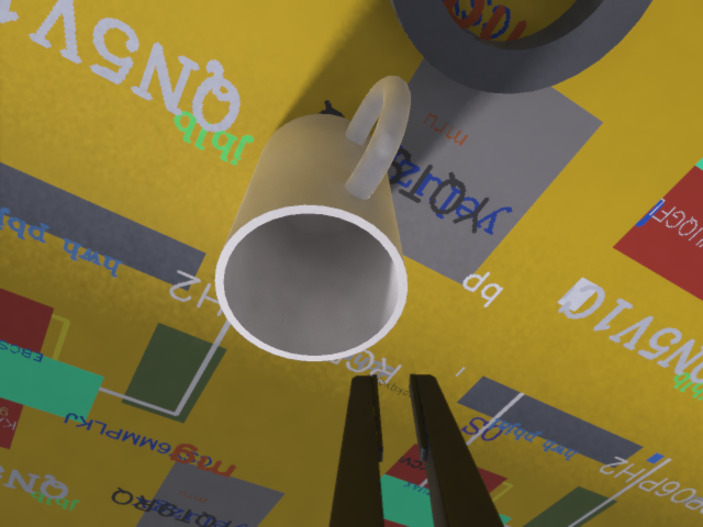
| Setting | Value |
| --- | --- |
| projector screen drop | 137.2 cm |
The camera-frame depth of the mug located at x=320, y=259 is 25.2 cm.
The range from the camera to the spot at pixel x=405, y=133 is 24.9 cm.
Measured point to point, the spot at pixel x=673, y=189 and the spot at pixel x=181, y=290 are 29 cm apart.
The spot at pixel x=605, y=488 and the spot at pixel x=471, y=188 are 32 cm apart.
